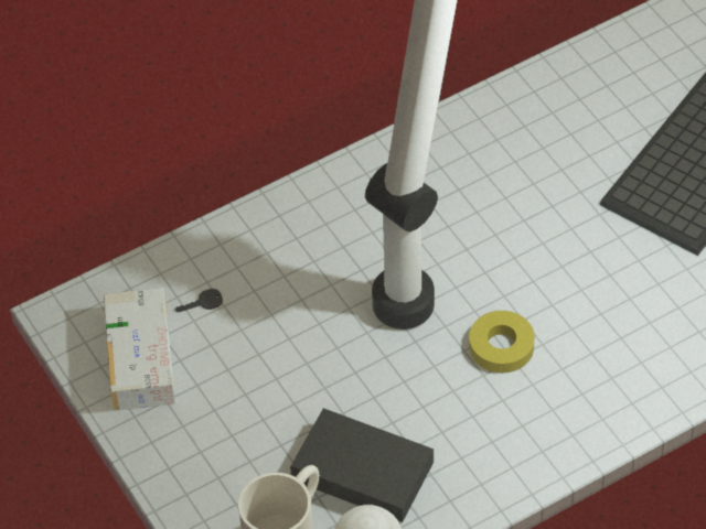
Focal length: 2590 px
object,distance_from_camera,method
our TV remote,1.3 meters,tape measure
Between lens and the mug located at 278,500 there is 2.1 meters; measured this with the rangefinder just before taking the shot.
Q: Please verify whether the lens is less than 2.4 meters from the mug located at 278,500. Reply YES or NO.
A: YES.
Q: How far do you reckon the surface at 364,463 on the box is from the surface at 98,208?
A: 1 meter.
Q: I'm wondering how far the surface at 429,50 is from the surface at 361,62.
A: 1.2 meters.
